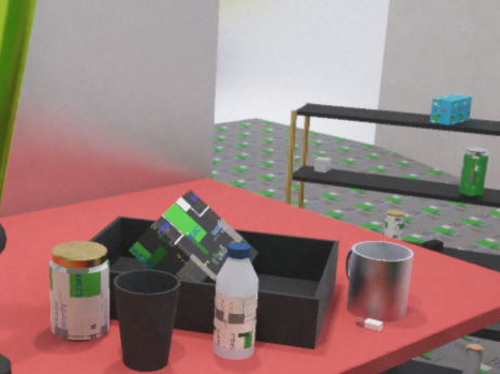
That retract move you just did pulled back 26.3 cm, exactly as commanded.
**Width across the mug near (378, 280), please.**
roughly 9 cm

